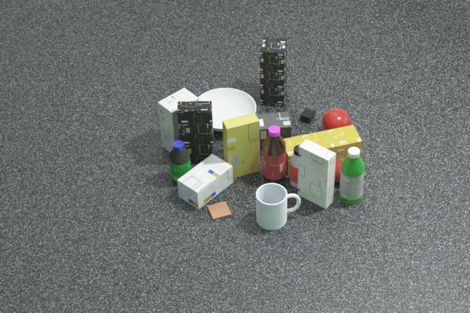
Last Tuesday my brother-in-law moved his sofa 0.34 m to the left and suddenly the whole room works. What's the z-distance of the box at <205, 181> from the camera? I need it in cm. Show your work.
Real size ≈ 9.4 cm
Edge pixels: (194, 167), (216, 195)
Apparent size = sqrt((216 - 194)^2 + (195 - 167)^2) = 36 px
Focal length ≈ 980 px
Depth = focal length * real size / apparent size = 980 * 9.4 / 36 = 255.9 cm
